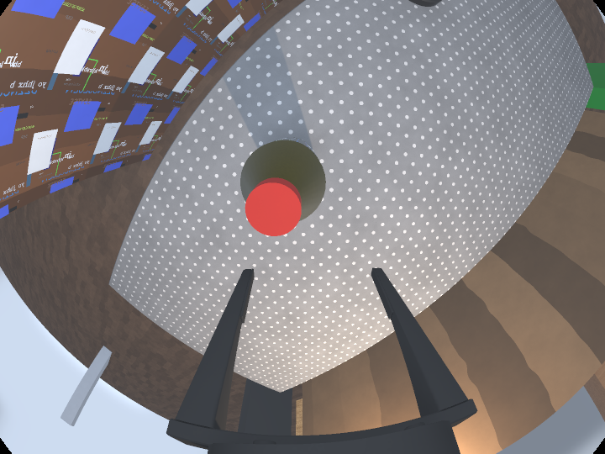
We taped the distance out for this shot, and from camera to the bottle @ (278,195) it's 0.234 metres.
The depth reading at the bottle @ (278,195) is 0.234 metres.
